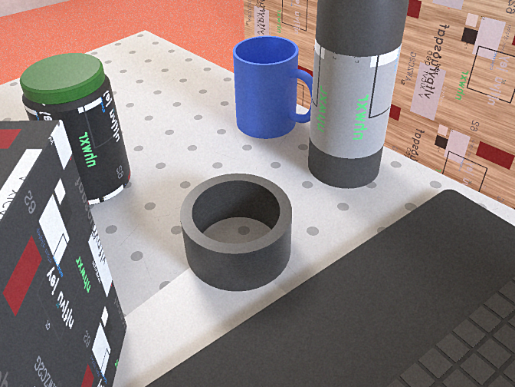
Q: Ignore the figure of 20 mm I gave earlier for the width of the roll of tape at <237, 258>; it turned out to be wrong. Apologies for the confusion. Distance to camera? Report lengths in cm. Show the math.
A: Real size ≈ 8.9 cm
Opposite edges: (182, 232), (290, 232)
Size in pixels = 290 − 182 = 108 px
Focal length ≈ 480 px
Distance = focal length × real size ÷ size in pixels = 480 × 8.9 ÷ 108 = 39.6 cm
